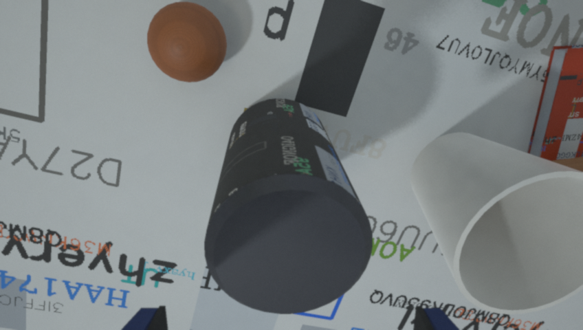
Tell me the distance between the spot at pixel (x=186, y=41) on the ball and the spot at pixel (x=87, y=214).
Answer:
roughly 15.8 cm
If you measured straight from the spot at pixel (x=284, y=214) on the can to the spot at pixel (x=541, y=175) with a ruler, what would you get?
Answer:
roughly 12.2 cm
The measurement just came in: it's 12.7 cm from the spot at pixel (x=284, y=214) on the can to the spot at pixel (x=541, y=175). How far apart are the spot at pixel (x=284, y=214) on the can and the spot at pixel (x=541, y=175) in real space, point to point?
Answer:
12.7 cm
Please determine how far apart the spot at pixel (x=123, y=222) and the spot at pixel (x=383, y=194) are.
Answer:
roughly 20.1 cm
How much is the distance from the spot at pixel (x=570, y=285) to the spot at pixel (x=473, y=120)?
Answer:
roughly 11.9 cm
